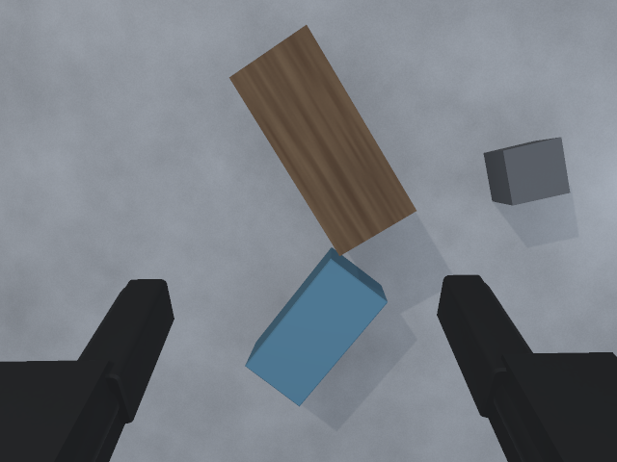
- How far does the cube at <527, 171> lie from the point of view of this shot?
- About 8.1 inches
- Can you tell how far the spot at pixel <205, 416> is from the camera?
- About 10.6 inches
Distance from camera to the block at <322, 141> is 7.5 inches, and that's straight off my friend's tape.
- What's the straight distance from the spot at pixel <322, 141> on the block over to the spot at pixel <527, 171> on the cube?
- About 4.1 inches
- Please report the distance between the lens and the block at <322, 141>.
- 7.5 inches
